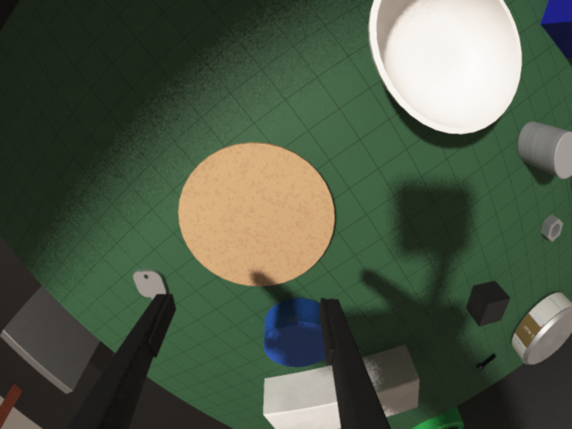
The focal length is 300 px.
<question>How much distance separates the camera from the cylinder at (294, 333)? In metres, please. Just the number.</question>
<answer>0.185</answer>
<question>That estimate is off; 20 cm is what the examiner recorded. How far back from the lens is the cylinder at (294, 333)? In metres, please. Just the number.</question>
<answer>0.2</answer>
